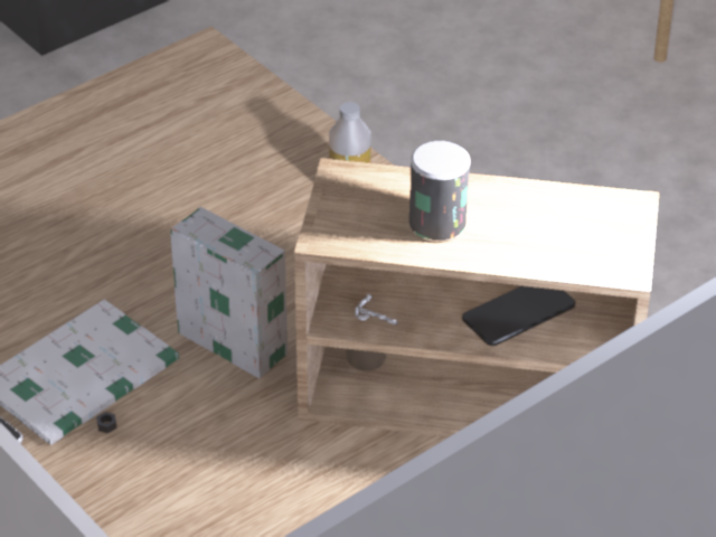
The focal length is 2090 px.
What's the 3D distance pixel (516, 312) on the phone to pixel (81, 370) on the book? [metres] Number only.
0.61
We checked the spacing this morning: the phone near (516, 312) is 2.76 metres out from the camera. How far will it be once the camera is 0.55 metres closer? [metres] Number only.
2.21
